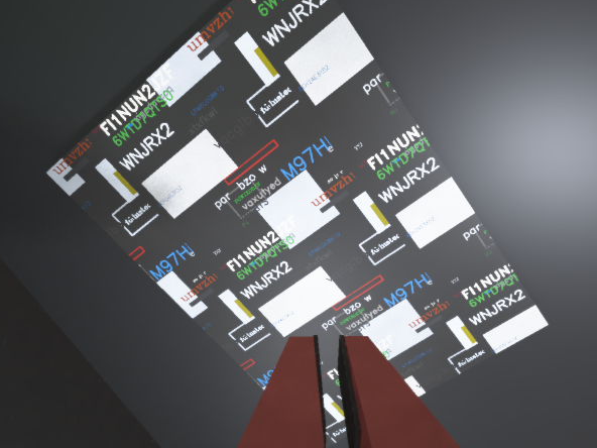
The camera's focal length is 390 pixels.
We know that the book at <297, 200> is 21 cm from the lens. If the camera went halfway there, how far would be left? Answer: 10.5 cm
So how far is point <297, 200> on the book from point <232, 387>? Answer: roughly 14.7 cm
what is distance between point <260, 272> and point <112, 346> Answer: roughly 11.9 cm
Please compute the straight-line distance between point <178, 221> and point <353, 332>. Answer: roughly 12.4 cm
